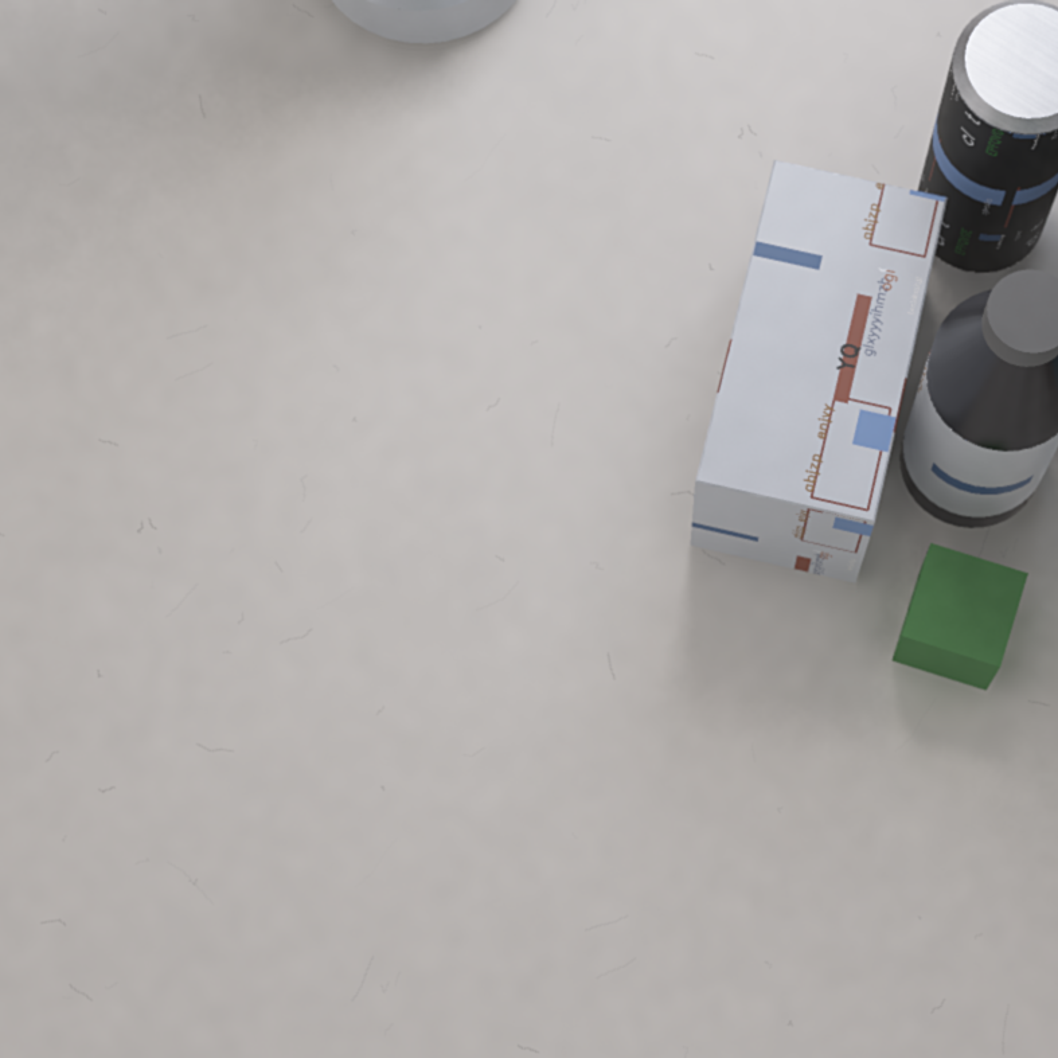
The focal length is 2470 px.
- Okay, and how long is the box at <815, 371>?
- 149mm
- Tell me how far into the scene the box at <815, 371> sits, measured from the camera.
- 904mm
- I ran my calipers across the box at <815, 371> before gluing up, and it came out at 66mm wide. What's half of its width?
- 33mm
